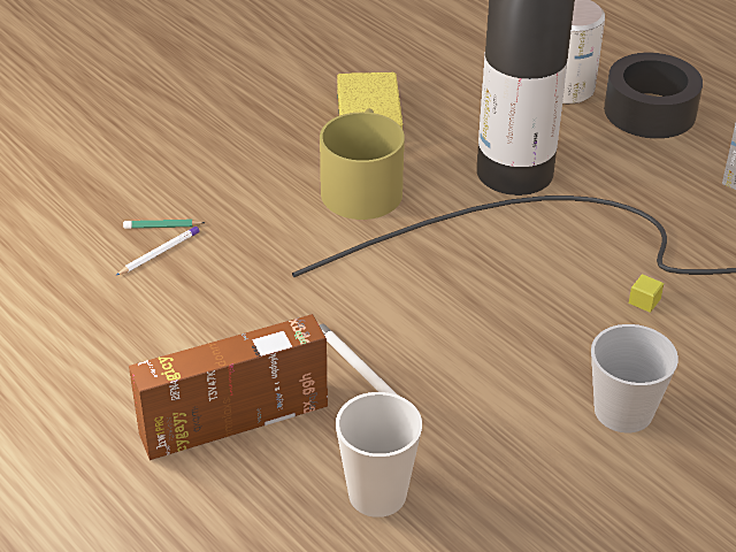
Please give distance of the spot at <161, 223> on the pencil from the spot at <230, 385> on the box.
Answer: 0.32m
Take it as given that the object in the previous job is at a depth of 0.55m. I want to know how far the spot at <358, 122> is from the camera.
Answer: 1.56m
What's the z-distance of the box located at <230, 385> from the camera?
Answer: 1.26m
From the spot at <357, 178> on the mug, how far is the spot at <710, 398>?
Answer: 0.43m
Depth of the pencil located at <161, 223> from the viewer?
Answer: 1.52m
